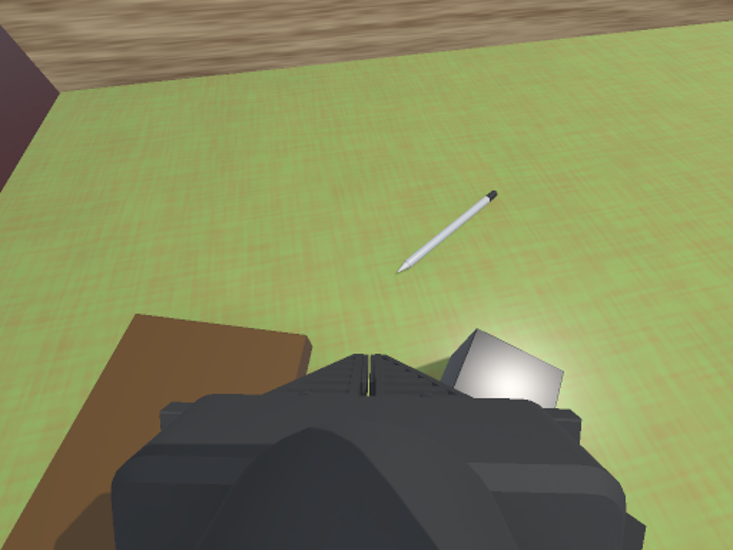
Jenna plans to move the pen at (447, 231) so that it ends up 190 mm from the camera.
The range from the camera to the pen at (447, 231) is 255 mm.
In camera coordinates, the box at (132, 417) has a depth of 164 mm.
